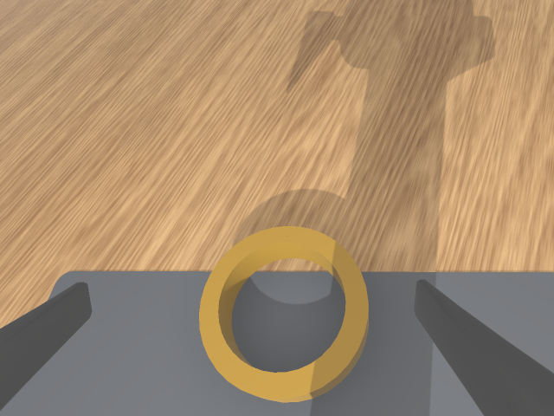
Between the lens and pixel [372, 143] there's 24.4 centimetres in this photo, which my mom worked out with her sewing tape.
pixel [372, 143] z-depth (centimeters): 24.4
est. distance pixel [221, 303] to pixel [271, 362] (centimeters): 4
